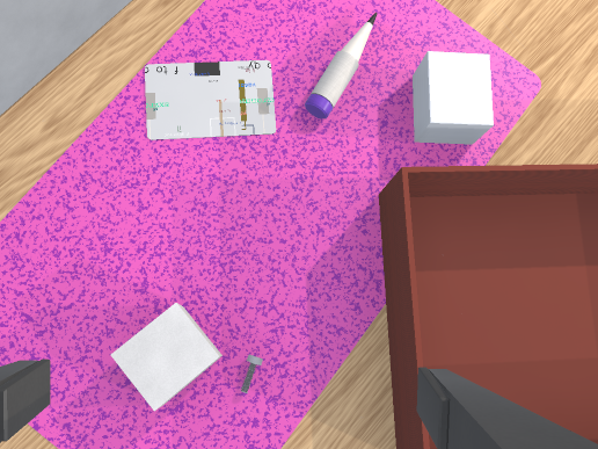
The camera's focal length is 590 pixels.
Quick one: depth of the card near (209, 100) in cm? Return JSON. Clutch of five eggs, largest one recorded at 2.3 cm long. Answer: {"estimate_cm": 39.9}
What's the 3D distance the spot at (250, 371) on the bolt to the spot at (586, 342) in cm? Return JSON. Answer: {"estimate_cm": 22.1}
